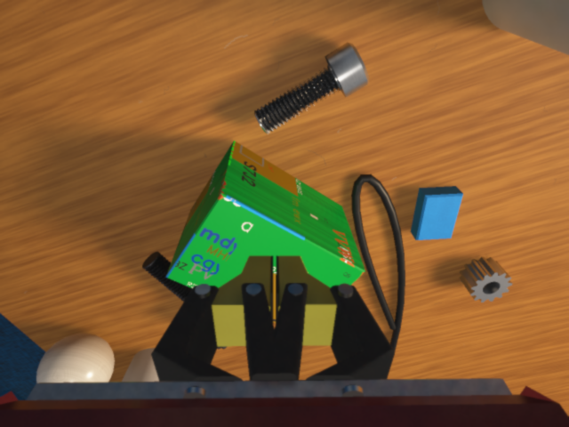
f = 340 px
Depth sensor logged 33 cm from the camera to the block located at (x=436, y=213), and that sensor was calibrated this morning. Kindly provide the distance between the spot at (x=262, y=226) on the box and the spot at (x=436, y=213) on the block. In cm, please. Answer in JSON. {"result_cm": 19}
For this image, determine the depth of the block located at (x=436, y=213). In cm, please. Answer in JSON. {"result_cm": 33}
